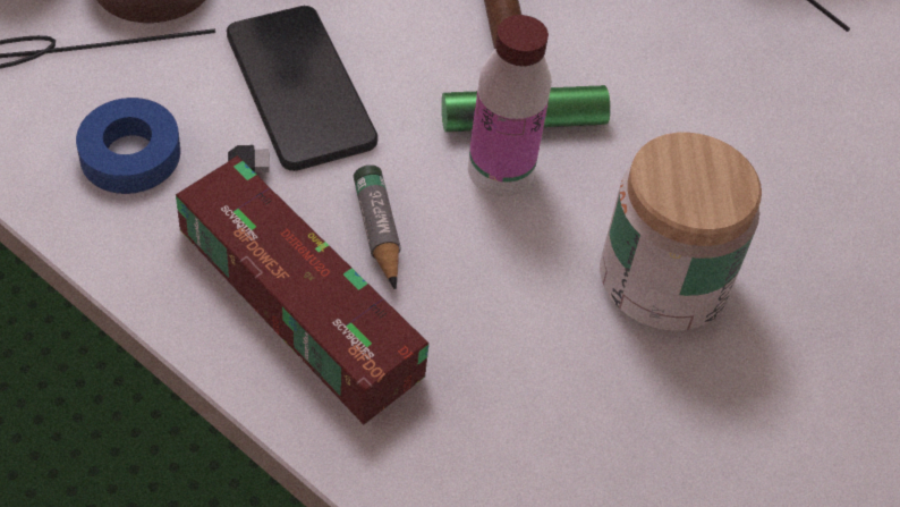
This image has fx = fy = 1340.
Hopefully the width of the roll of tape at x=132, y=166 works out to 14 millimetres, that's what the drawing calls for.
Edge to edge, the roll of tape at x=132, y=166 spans 67 millimetres.
